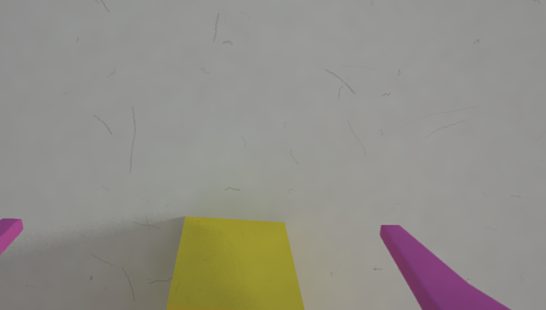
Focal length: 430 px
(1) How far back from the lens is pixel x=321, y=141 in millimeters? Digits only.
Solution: 155
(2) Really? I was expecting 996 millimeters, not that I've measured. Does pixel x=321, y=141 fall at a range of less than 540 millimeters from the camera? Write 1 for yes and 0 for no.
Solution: 1
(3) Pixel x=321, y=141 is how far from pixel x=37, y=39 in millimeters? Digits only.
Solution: 100
